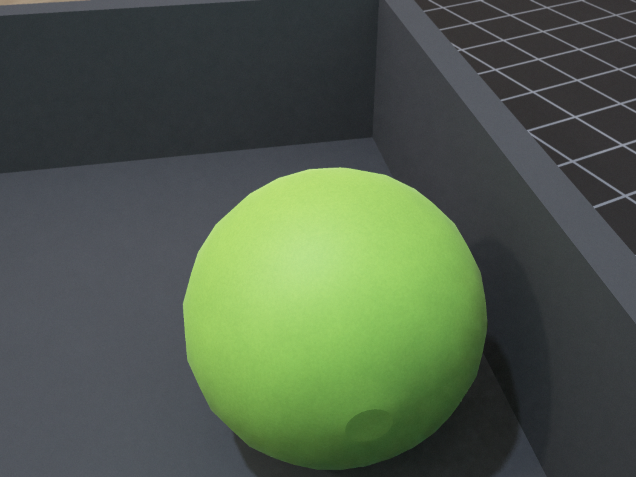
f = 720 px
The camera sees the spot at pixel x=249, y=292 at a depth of 0.164 metres.
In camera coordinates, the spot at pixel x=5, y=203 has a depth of 0.314 metres.
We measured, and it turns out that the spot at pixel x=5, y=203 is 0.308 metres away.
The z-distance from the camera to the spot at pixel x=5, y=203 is 0.308 metres.
